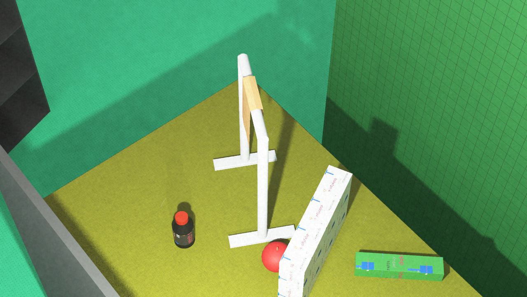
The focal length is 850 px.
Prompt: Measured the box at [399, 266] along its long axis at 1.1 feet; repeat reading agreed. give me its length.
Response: 1.1 feet

